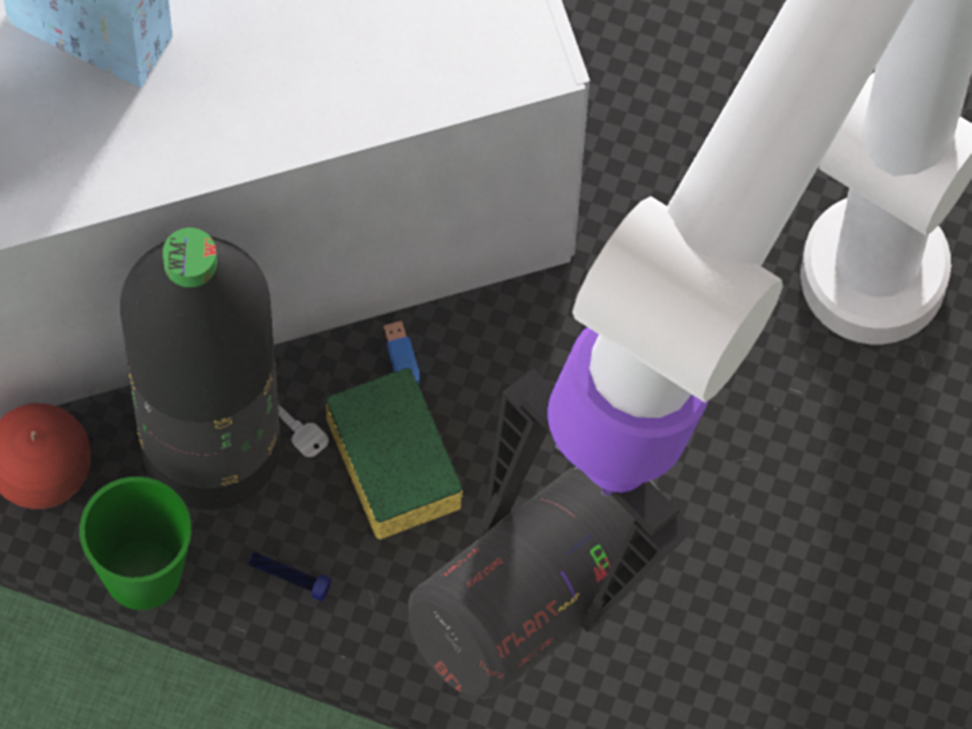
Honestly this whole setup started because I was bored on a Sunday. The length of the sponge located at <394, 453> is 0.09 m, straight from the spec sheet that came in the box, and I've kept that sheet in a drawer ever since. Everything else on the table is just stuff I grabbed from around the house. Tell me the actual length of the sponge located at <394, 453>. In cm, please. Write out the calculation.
Physical span: about 9.0 cm (as stated)
Answer: 9.0 cm
